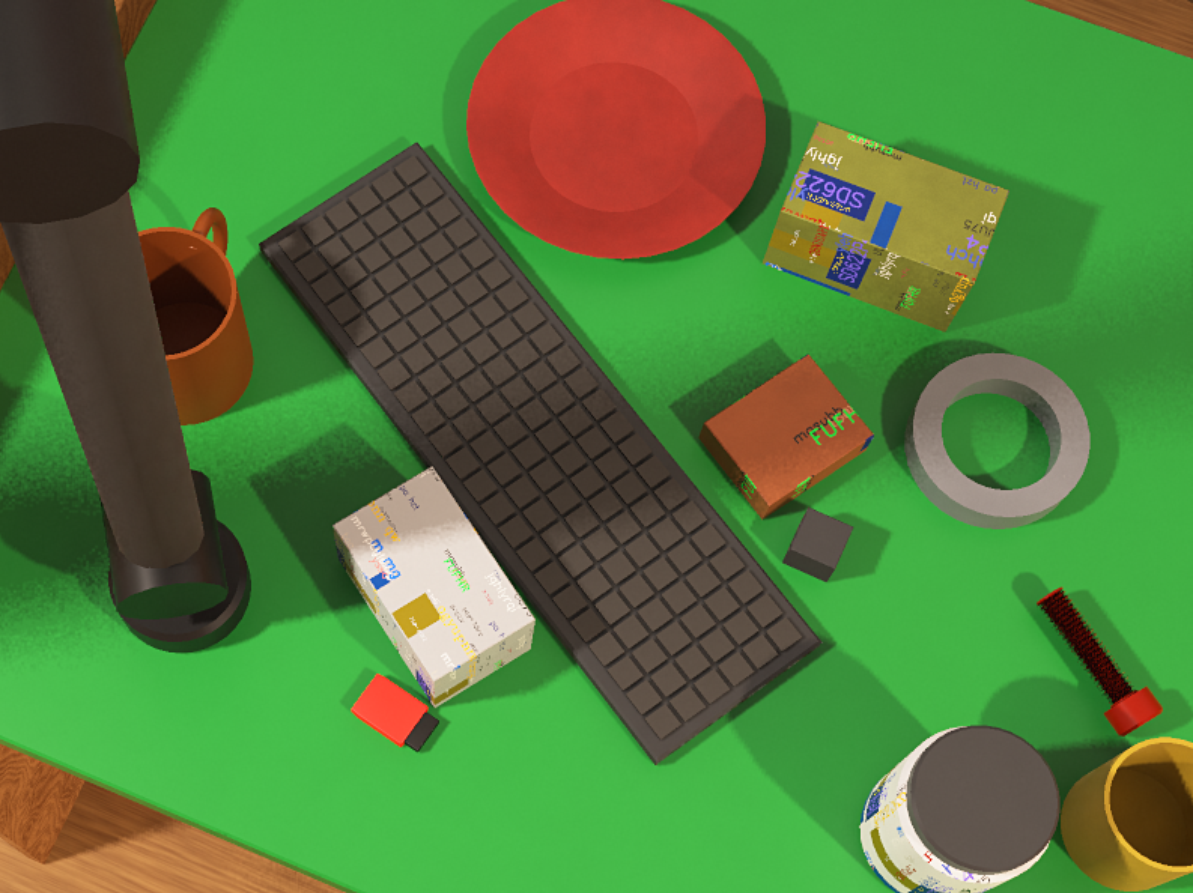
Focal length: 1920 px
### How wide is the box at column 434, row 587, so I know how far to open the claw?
about 7.8cm

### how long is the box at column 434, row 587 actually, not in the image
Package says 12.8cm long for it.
12.8cm

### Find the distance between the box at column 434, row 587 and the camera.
about 114.6cm

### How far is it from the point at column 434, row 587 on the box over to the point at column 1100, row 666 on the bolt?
about 41.4cm

